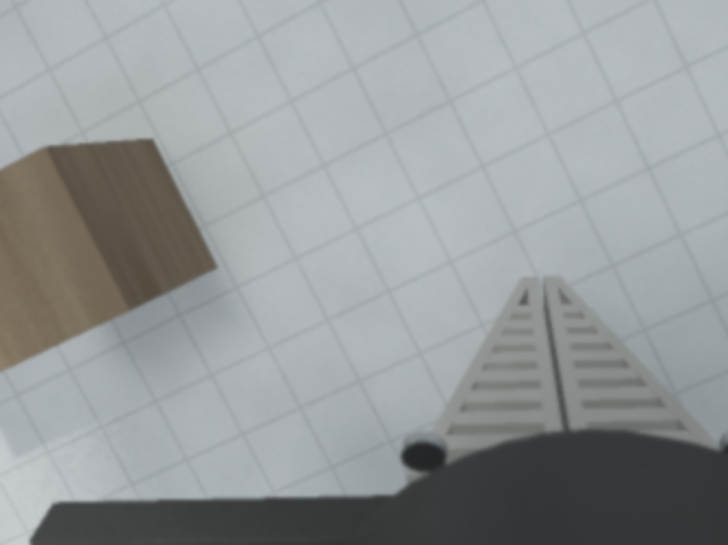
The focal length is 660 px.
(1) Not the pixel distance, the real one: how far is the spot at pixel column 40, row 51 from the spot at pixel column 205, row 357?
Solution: Estimated: 74 mm.
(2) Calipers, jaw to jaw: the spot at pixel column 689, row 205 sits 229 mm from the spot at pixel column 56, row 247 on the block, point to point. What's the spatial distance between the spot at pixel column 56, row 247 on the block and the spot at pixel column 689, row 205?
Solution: 229 mm
